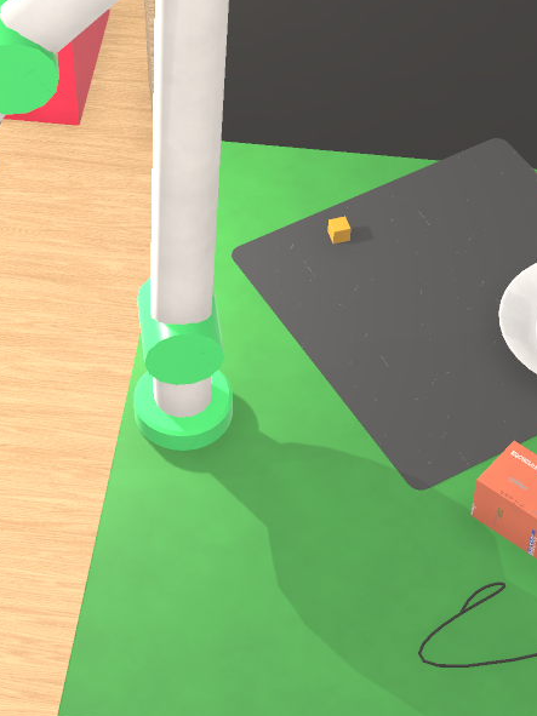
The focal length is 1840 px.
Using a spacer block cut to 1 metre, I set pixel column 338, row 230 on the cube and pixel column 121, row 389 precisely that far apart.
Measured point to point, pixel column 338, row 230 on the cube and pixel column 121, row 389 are 1 metre apart.
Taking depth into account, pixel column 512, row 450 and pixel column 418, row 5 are 0.9 metres apart.
